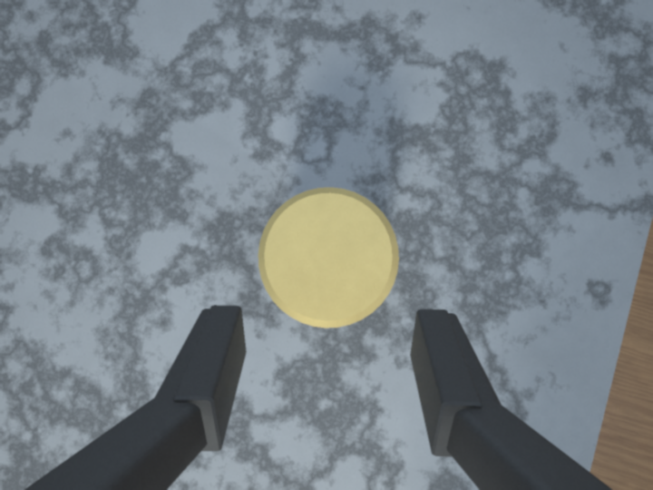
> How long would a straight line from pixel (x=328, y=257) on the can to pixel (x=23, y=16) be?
It's about 34.9 centimetres.
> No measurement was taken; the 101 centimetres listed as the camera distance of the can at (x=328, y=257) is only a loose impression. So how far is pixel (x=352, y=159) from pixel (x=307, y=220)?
Straight line: 13.2 centimetres.
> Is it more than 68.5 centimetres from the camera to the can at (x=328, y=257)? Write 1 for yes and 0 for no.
0
